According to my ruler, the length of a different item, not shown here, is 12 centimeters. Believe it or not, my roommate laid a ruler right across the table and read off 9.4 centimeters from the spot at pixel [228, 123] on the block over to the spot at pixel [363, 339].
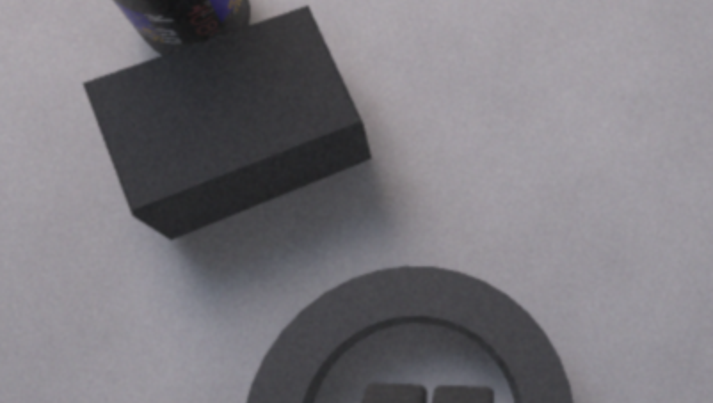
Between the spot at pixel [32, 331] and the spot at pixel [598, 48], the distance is 25.2 centimeters.
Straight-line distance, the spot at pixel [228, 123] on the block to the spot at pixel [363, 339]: 9.4 centimeters.
